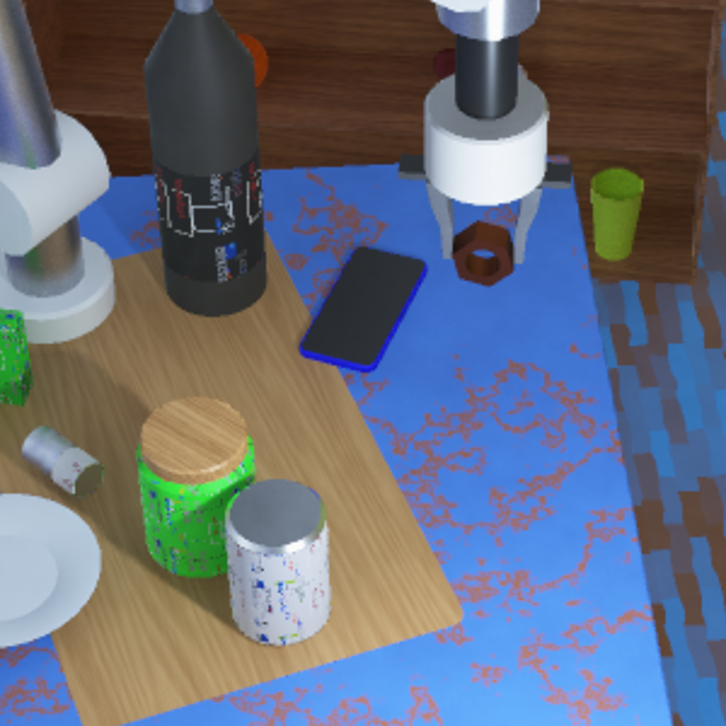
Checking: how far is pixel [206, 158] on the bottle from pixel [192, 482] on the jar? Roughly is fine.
about 0.3 metres
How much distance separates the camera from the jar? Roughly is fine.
about 1.8 metres
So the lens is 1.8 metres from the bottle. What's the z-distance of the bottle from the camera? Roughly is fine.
1.8 metres
